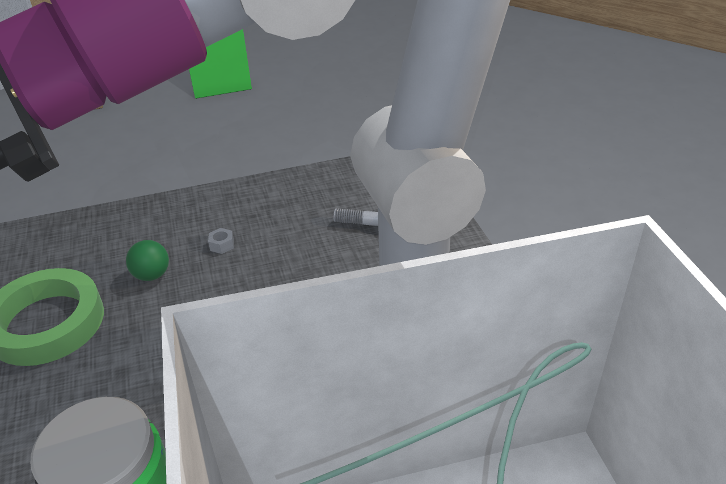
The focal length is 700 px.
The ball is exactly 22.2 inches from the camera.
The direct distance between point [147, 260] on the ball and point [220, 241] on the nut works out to 2.7 inches.
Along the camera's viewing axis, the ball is 22.2 inches out.
